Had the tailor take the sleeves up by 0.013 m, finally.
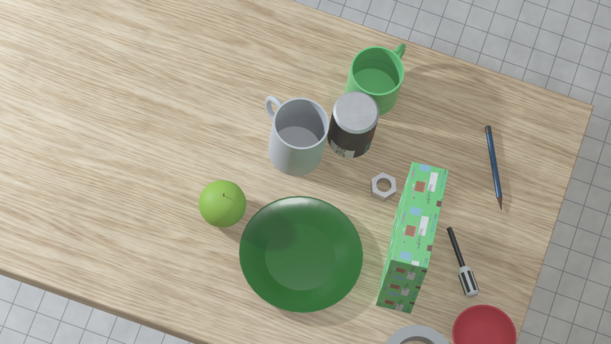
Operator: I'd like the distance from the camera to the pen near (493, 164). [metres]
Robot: 3.89 m
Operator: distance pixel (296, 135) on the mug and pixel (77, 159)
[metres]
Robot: 0.36 m
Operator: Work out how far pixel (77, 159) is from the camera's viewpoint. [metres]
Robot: 3.84 m
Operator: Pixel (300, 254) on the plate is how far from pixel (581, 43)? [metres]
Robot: 1.27 m
